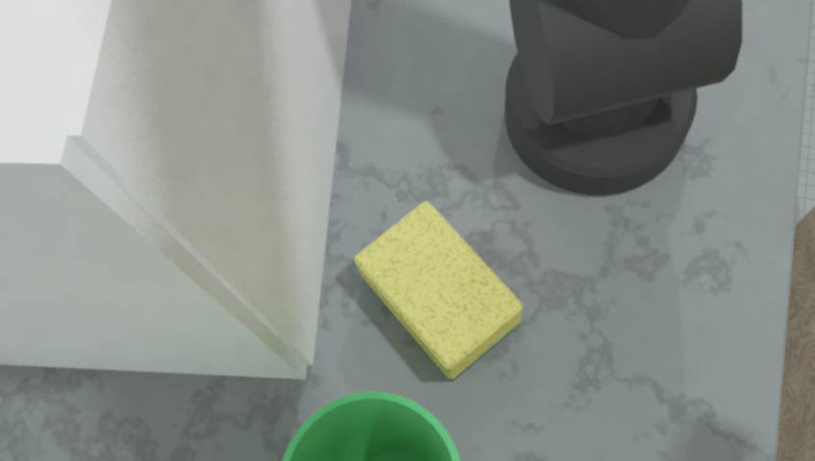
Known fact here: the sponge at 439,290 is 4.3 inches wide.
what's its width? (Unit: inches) 4.3 inches
